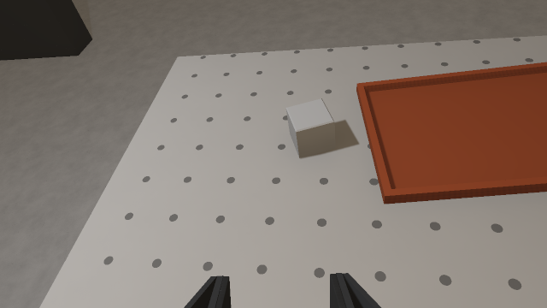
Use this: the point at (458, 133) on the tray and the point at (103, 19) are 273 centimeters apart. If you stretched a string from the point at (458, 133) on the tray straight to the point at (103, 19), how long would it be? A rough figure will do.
273 centimeters
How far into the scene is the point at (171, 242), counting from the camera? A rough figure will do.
41 centimeters
